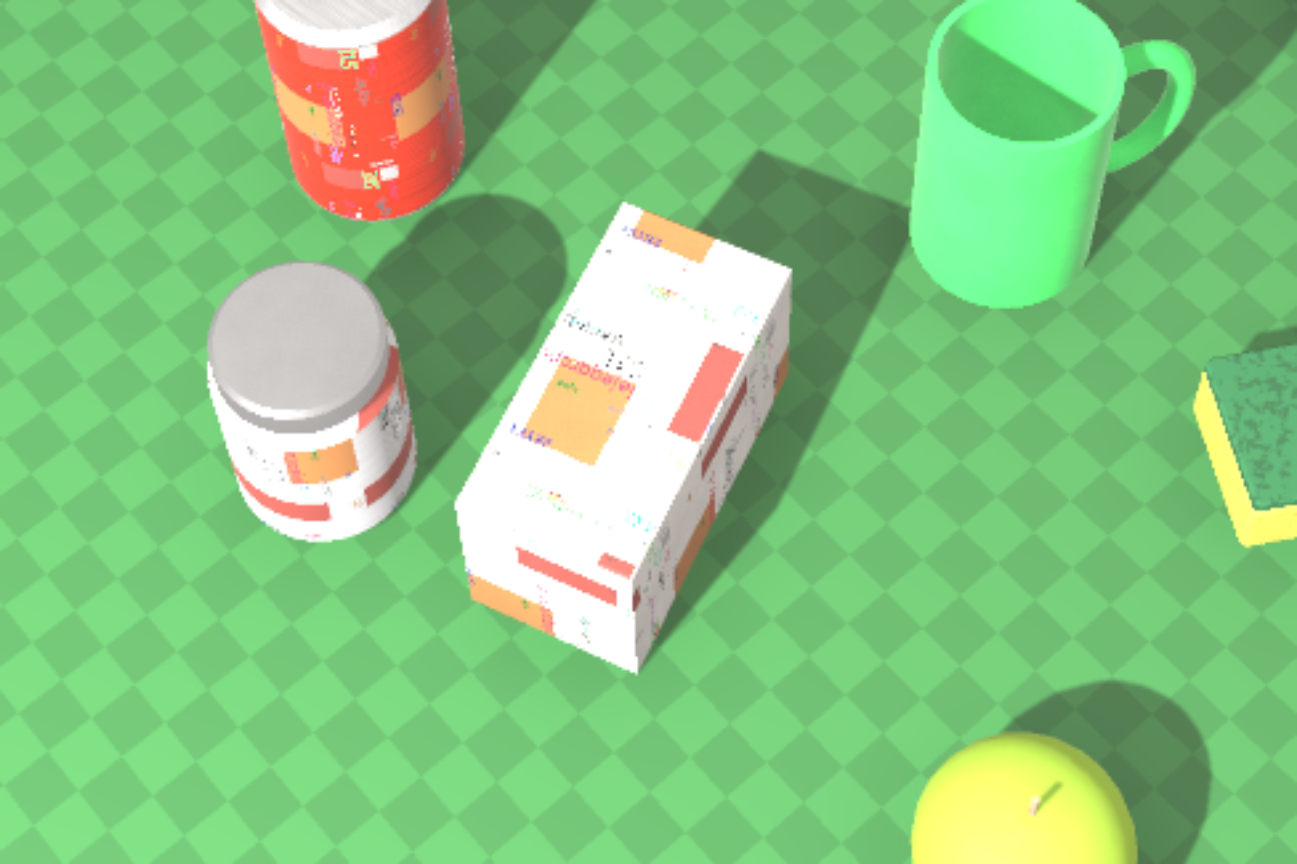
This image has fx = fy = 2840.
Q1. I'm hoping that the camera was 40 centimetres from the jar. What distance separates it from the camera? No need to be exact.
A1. 91 centimetres.

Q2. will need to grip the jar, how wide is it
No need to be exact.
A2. 6 centimetres.

